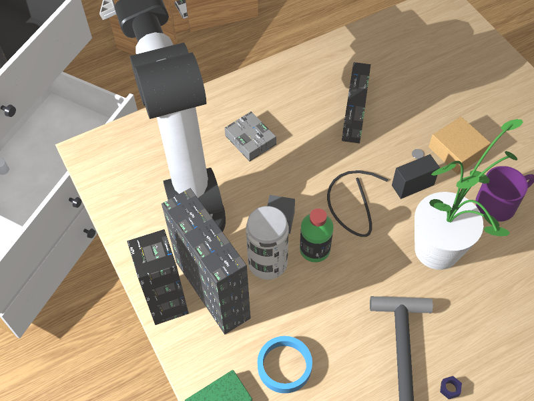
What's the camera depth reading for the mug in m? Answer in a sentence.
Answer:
The z-distance from the camera to the mug is 1.45 m.
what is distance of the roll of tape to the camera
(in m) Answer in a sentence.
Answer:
The camera is separated from the roll of tape by 1.27 m.
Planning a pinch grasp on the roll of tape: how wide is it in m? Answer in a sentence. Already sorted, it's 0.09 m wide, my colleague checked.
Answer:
Measured across, the roll of tape comes to 0.09 m.
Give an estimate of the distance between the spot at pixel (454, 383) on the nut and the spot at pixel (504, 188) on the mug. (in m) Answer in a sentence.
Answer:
From the spot at pixel (454, 383) on the nut to the spot at pixel (504, 188) on the mug it is 0.41 m.
